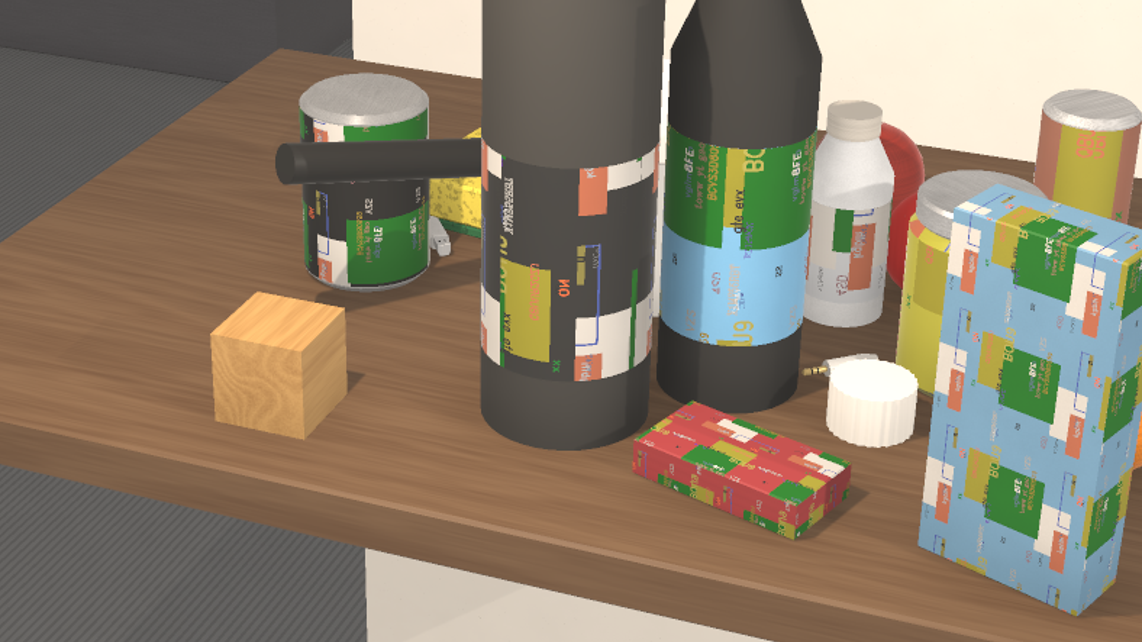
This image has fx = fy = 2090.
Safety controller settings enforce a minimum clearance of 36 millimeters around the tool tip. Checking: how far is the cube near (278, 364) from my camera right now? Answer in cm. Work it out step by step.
Physical size ~ 7.3 cm
Edges: (211, 352), (345, 377)
Size in pixels = sqrt((345 - 211)**2 + (377 - 352)**2) = 136 px
Depth = focal length * physical size / size in pixels = 2090 * 7.3 / 136 = 112.2 cm
